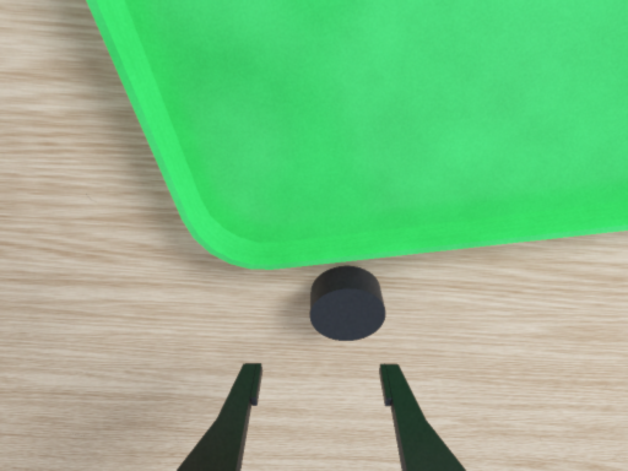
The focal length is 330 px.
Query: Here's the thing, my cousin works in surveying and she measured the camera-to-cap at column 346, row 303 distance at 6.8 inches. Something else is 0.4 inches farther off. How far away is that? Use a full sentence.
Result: Going by the figure you gave, it's 7.2 inches.
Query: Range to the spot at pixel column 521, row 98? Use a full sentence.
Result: The distance between the lens and the spot at pixel column 521, row 98 is 5.1 inches.
